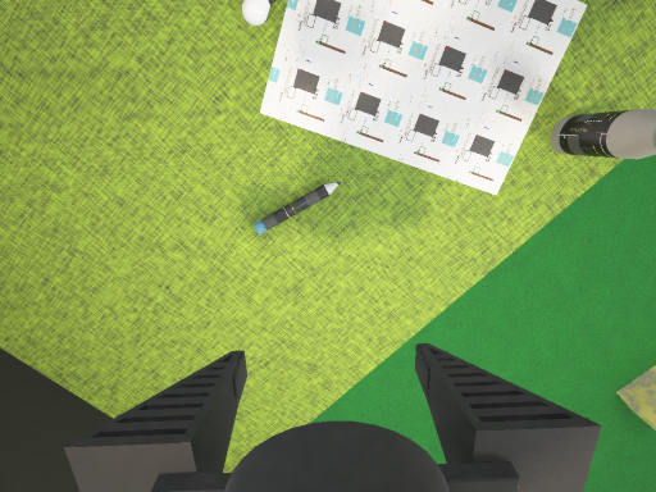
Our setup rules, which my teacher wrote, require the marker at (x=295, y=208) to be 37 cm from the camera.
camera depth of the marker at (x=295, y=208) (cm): 39.3
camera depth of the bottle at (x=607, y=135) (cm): 31.5
